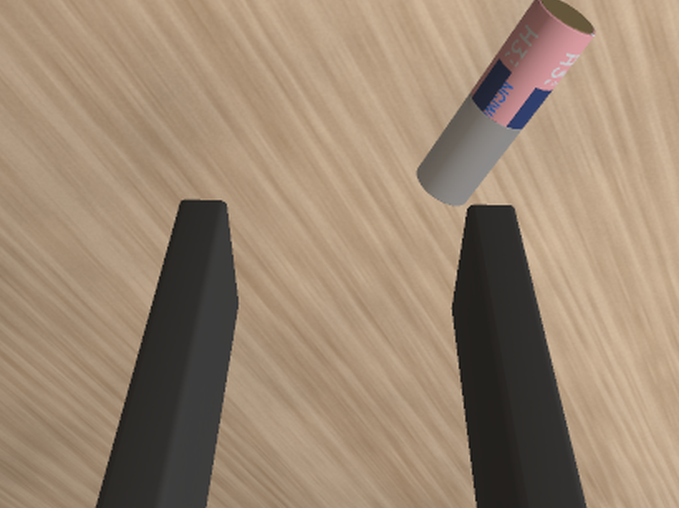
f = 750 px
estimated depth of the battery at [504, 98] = 0.157 m
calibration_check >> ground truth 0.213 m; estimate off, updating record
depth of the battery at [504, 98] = 0.213 m
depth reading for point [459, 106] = 0.237 m
